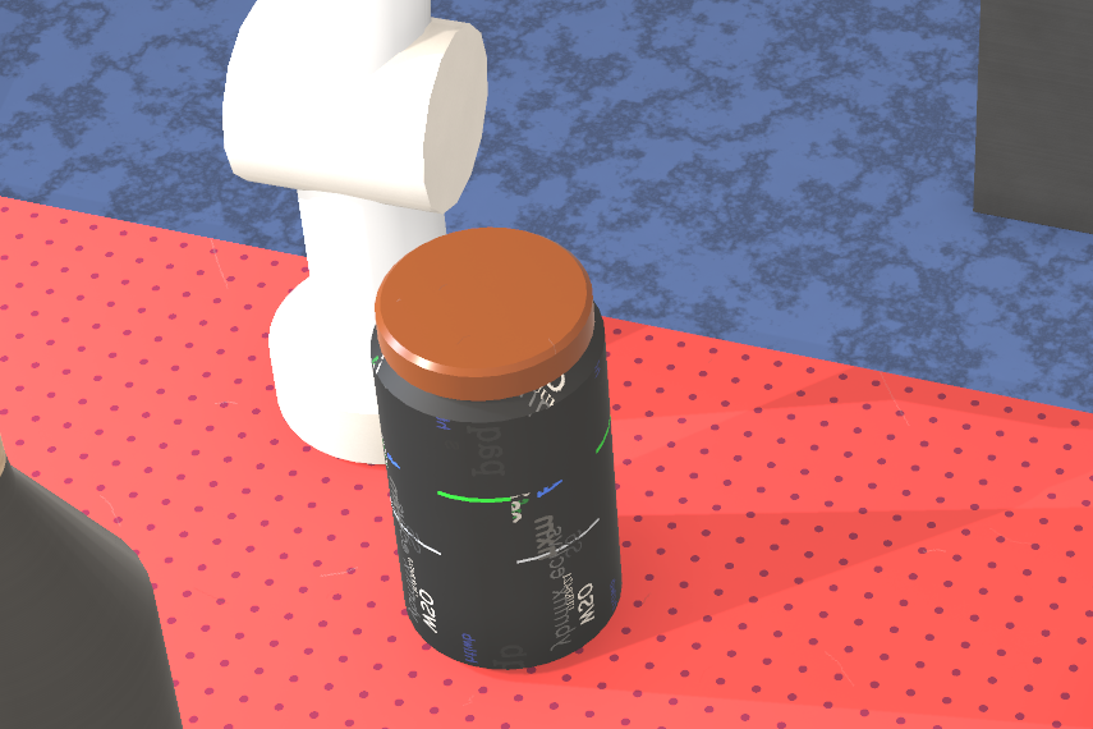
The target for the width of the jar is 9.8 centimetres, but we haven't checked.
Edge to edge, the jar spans 7.7 centimetres.
